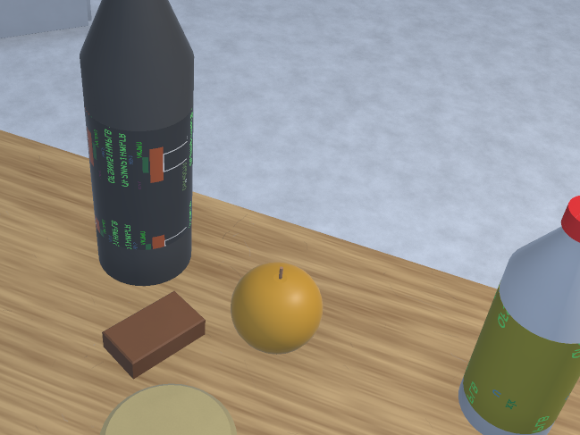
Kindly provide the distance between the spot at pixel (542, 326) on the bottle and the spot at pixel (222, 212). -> Approx. 320 millimeters
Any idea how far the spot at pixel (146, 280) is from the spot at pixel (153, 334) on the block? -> Approx. 67 millimeters
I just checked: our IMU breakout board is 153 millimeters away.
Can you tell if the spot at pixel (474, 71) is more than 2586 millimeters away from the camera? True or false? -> False
